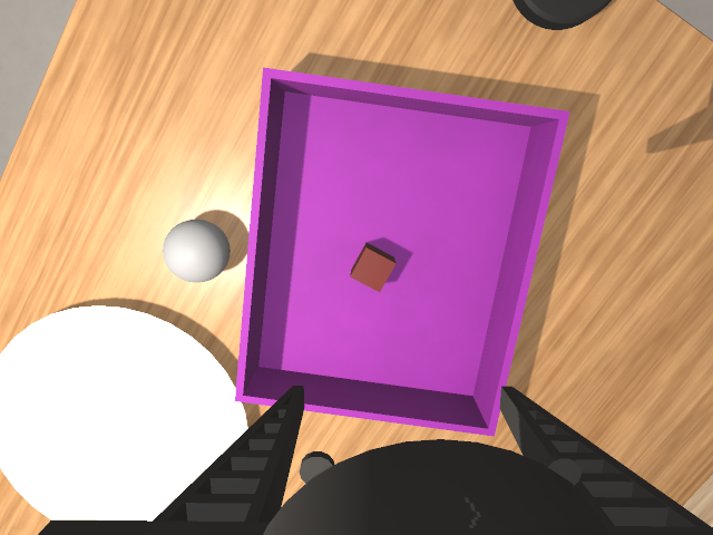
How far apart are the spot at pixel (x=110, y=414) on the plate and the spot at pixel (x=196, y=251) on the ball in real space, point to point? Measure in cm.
Somewhere around 22.7 cm.
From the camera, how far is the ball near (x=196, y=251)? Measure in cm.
I'd say 36.5 cm.
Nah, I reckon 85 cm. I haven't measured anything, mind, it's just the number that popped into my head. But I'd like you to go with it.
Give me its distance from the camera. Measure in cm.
Somewhere near 36.5 cm.
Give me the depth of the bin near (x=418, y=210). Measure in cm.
Around 40.5 cm.
